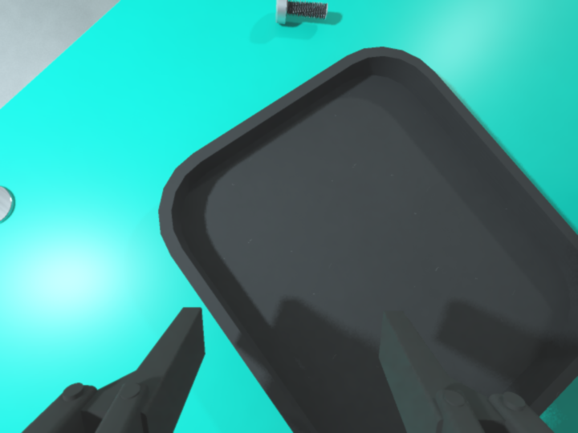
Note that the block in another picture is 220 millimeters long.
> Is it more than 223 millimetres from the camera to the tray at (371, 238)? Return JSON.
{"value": false}
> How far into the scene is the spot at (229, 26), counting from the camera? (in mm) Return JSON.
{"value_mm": 209}
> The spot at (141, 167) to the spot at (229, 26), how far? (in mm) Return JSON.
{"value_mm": 115}
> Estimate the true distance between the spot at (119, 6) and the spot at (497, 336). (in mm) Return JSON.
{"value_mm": 320}
